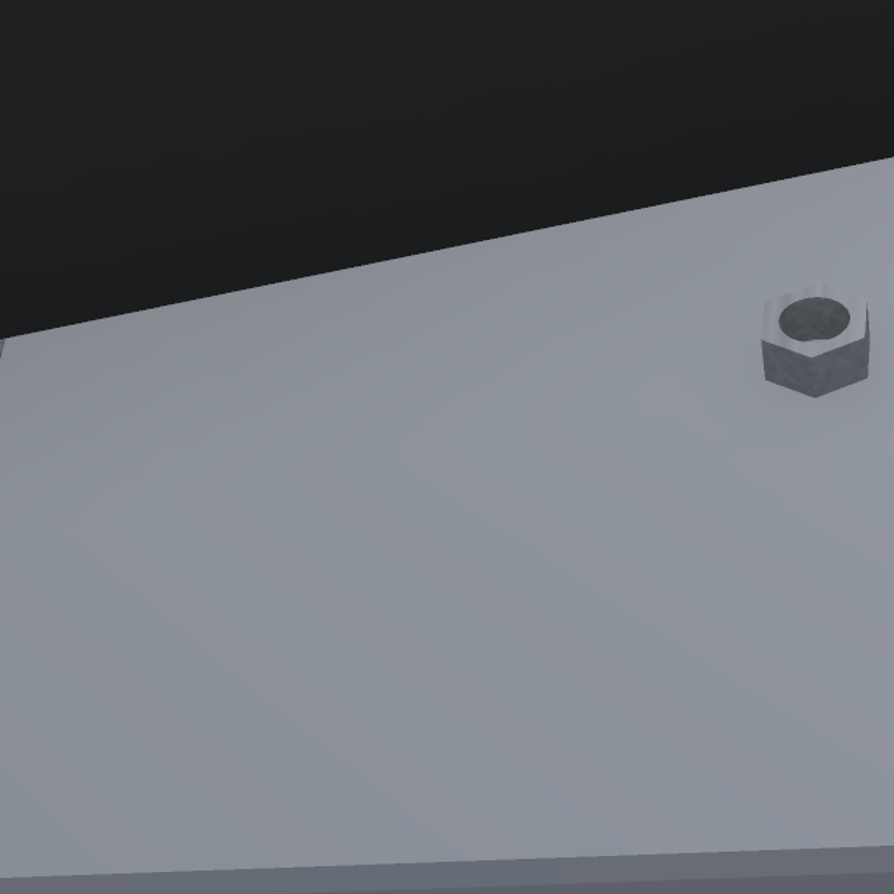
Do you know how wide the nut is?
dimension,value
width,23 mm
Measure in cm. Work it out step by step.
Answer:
True size ≈ 2.3 cm (from the question)
So the width is 2.3 cm.
